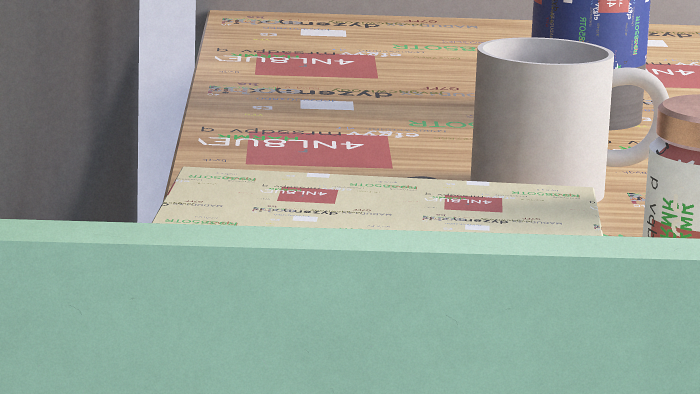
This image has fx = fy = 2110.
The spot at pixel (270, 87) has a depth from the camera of 145.4 cm.
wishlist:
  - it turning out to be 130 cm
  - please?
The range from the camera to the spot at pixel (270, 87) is 145.4 cm.
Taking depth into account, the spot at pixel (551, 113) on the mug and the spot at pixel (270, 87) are 33.6 cm apart.
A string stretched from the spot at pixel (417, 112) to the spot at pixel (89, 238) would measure 85.7 cm.
